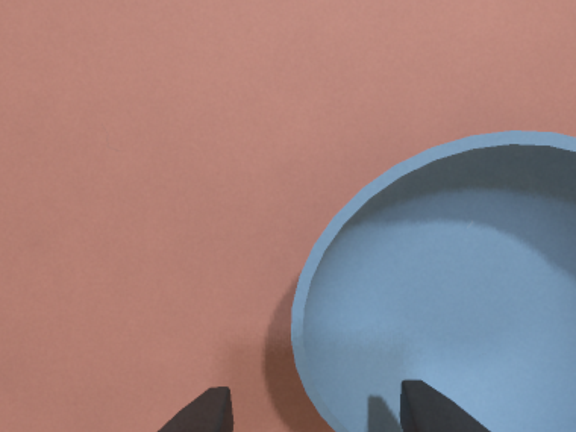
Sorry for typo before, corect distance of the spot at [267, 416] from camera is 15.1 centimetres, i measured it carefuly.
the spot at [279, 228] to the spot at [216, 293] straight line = 2.8 centimetres
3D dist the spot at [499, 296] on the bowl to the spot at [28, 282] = 13.7 centimetres
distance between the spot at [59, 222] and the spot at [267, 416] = 8.8 centimetres
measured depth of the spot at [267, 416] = 15.1 centimetres
